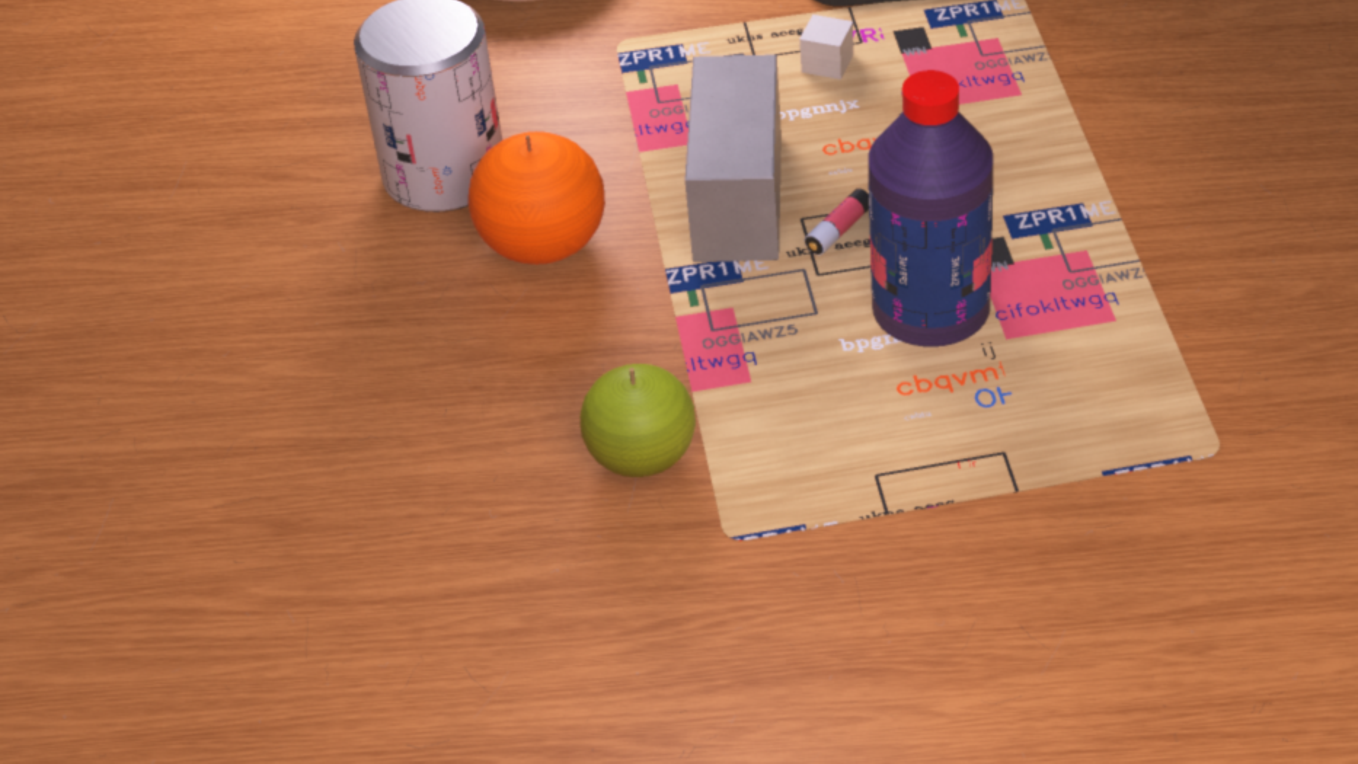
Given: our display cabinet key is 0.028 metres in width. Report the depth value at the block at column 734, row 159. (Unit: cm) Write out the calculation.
Actual size ≈ 5.3 cm
Endpoints: (686, 158), (780, 158)
Size in the image = 780 - 686 = 94 px
Focal length ≈ 2360 px
Distance from the camera = focal length · actual size / size in the image = 2360 · 5.3 / 94 = 133.1 cm
